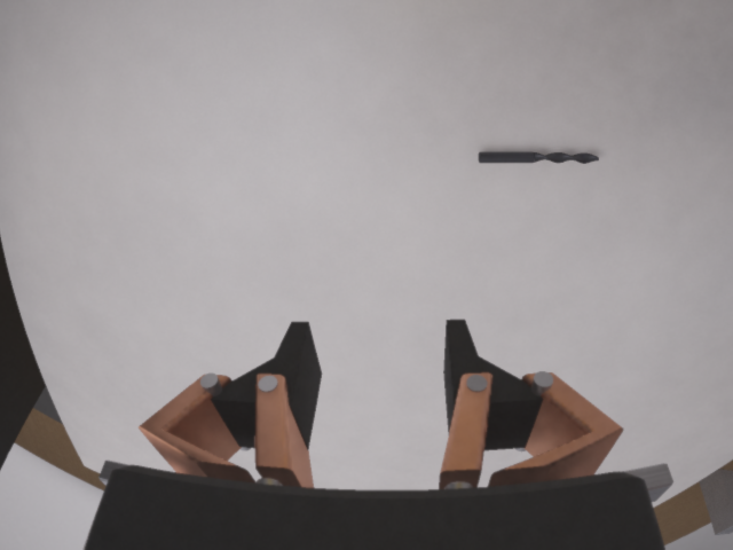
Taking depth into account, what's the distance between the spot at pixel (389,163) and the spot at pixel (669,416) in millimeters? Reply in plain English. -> In the real scene, the spot at pixel (389,163) and the spot at pixel (669,416) are separated by 365 millimeters, point to point.
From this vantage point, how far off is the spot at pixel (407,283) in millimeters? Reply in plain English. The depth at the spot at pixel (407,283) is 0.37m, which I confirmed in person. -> In camera coordinates, the spot at pixel (407,283) has a depth of 370 millimeters.
